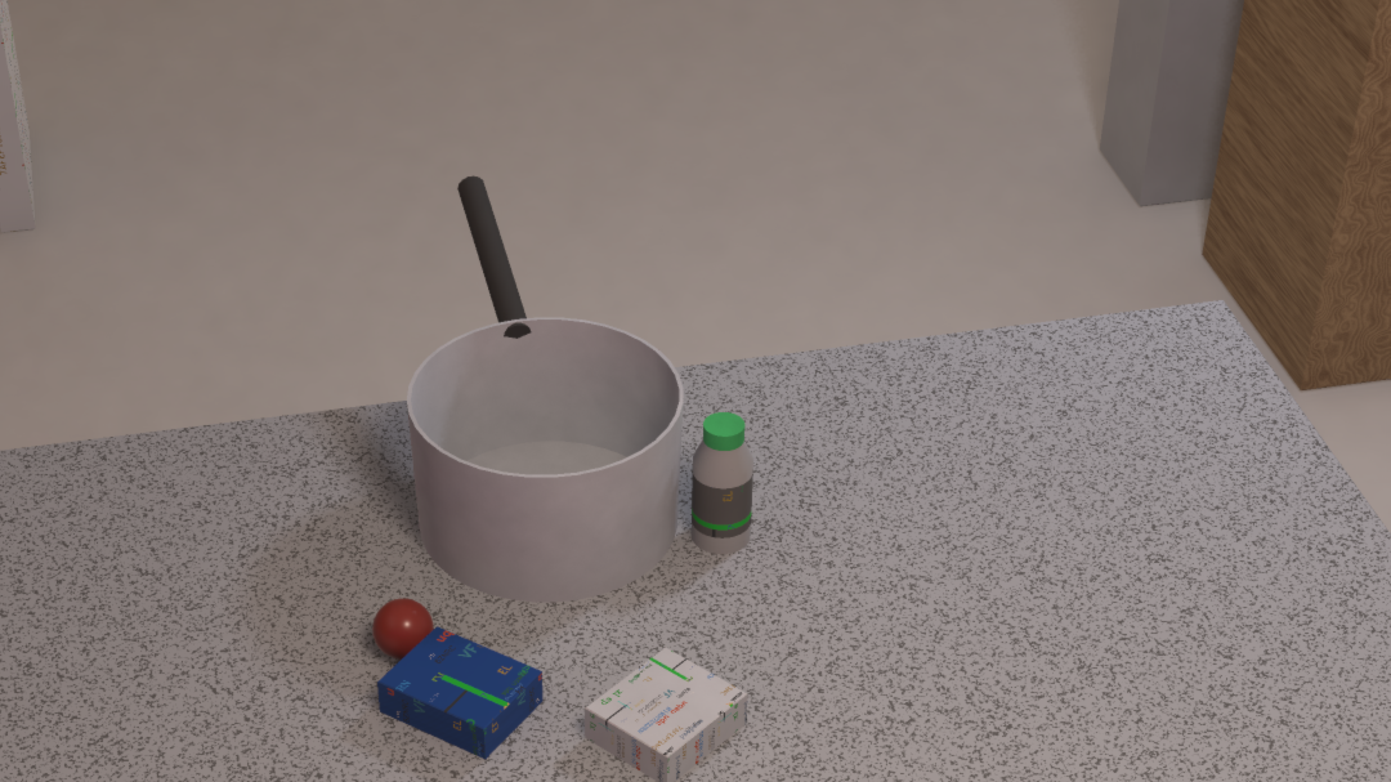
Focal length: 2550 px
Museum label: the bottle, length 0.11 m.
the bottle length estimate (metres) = 0.11
